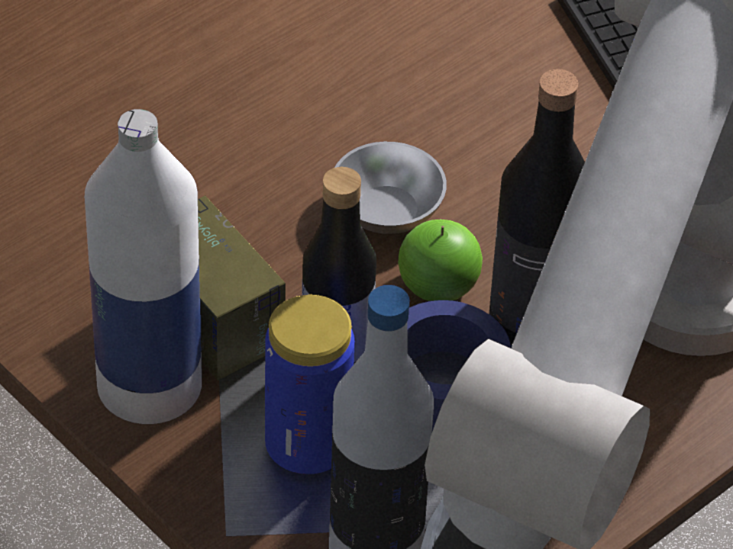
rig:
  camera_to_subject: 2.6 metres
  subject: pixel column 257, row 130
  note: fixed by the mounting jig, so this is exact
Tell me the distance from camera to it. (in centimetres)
The depth is 260 centimetres.

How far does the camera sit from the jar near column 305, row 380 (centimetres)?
Depth: 224 centimetres.

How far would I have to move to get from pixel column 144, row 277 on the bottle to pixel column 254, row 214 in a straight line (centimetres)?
31 centimetres

